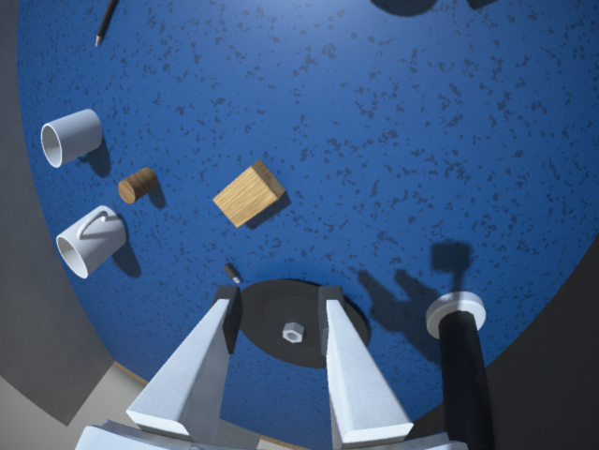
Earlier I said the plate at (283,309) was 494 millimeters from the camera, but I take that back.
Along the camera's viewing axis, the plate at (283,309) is 439 millimeters out.
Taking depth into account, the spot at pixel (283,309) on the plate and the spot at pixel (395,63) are 377 millimeters apart.
